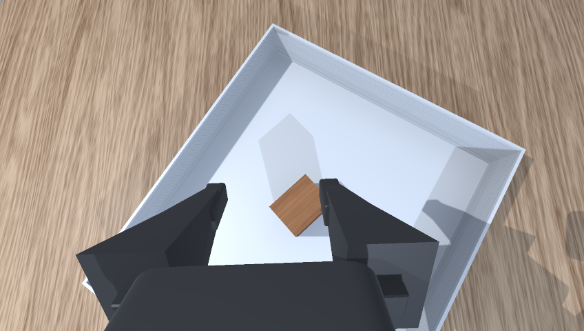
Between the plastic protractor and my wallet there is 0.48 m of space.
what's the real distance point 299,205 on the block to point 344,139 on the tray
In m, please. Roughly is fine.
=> 0.1 m
